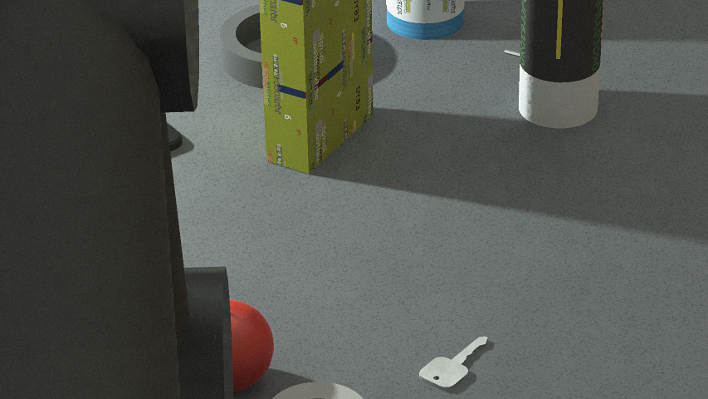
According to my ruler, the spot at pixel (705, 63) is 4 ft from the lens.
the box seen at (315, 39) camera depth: 4 ft
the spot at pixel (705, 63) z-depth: 4 ft
